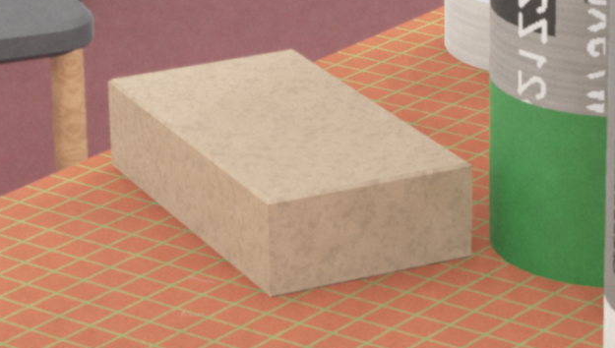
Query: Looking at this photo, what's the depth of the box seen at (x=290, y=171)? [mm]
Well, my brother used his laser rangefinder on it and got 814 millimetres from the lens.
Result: From what you told me, 814 millimetres.
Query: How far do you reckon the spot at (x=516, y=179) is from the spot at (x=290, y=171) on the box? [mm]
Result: It comes to 65 millimetres.
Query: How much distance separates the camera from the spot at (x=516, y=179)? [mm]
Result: The depth is 813 millimetres.
